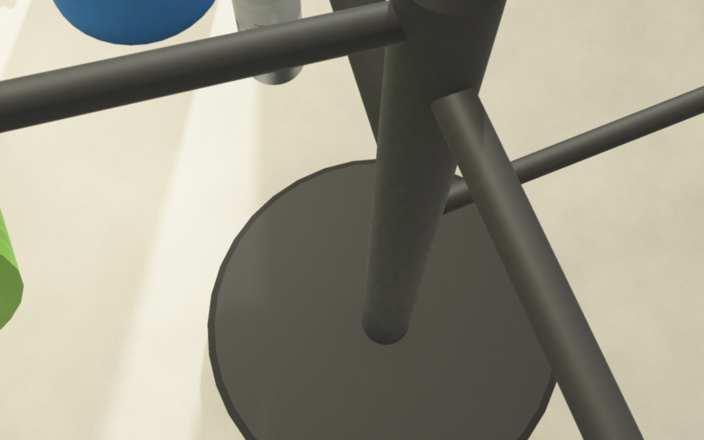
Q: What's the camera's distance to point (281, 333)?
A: 13.9 inches
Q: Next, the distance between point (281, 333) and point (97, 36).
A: 5.9 inches
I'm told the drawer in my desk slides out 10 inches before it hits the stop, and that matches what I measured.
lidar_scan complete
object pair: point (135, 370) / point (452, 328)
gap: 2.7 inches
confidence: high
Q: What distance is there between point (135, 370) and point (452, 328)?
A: 2.7 inches
